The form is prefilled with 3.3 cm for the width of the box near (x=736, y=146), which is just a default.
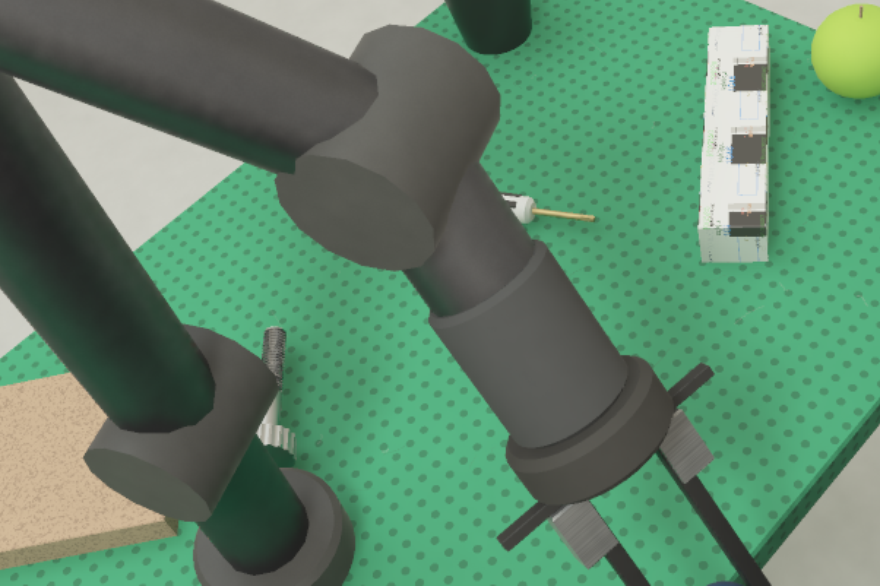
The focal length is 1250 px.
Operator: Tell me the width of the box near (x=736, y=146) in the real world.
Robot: 4.5 cm.
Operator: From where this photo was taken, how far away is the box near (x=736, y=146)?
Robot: 87.3 cm.
